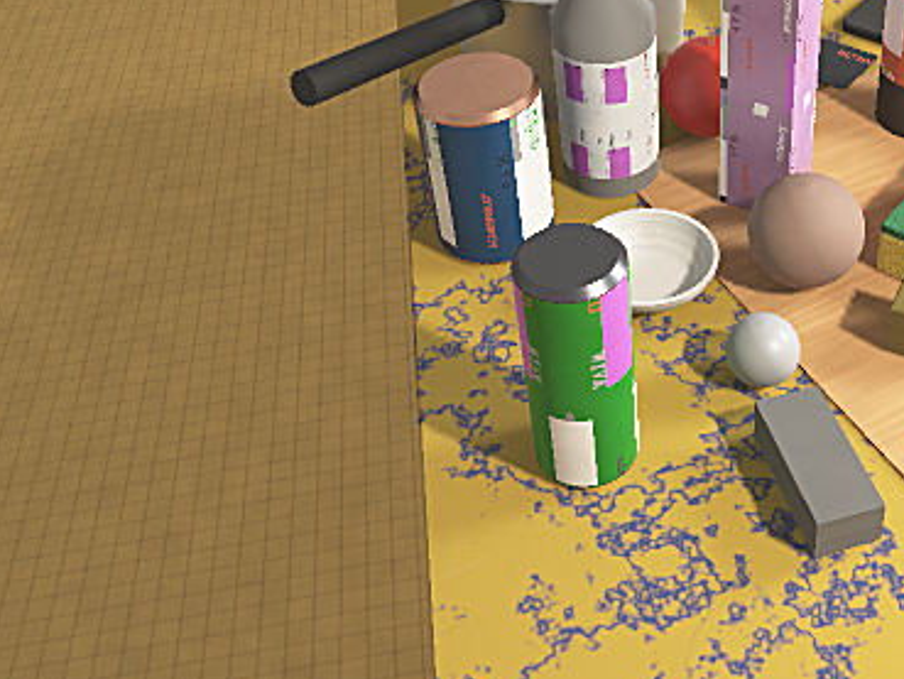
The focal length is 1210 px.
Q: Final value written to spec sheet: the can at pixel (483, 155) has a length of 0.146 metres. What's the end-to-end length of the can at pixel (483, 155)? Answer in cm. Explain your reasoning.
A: Physical span ~ 14.6 cm (given)
Answer: 14.6 cm
